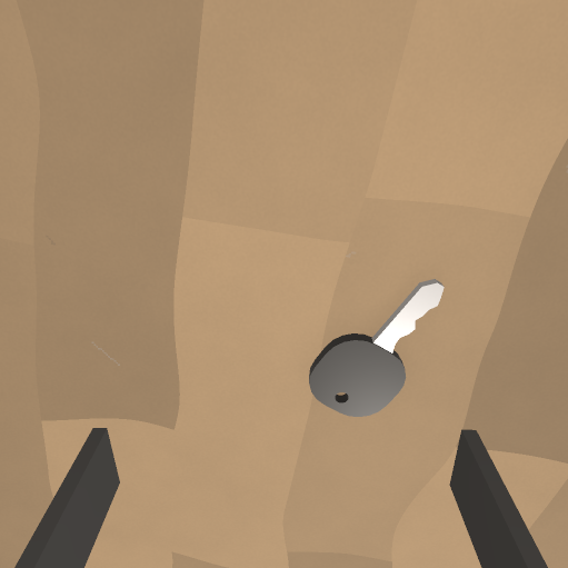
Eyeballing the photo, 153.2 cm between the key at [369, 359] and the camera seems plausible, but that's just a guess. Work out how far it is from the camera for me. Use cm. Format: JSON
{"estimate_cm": 12}

